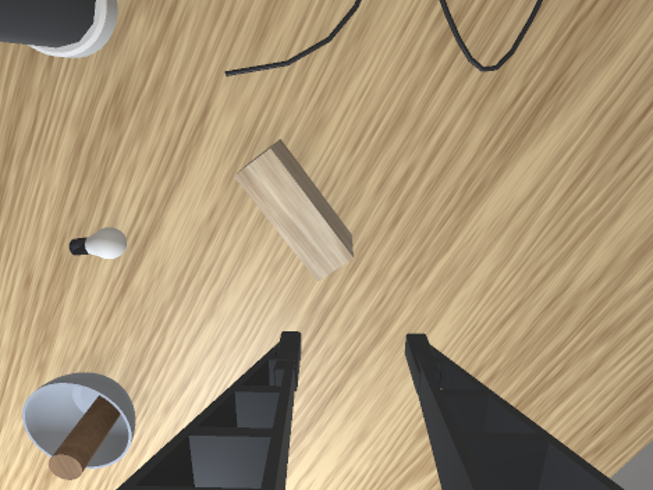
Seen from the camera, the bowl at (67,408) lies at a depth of 0.483 m.
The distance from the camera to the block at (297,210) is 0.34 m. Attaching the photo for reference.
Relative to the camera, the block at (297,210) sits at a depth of 0.34 m.
